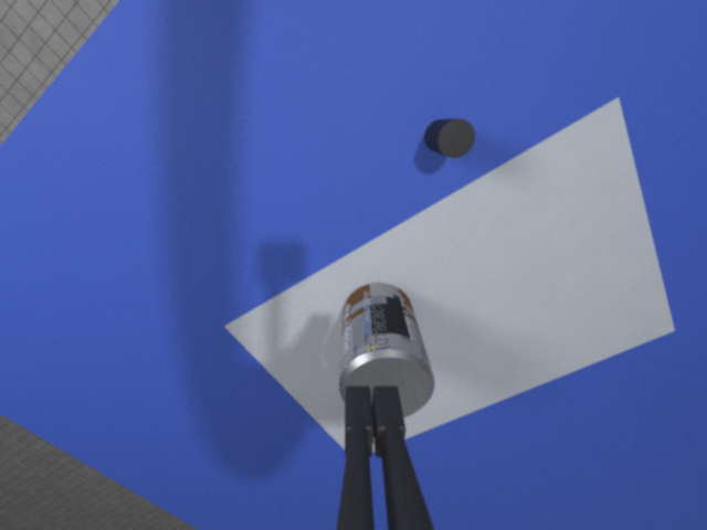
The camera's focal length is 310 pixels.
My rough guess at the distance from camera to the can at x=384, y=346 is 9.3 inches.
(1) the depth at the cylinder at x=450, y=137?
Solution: approx. 8.6 inches
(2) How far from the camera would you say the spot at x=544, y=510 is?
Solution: approx. 19.5 inches
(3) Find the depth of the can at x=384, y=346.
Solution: approx. 9 inches
